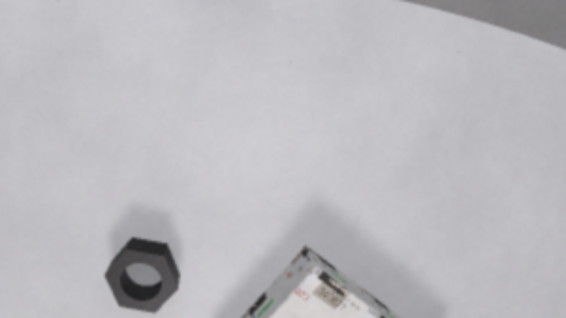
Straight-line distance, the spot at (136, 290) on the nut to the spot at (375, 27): 8 inches.
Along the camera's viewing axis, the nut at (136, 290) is 10 inches out.
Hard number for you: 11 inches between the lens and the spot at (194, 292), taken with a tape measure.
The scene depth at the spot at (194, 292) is 11 inches.
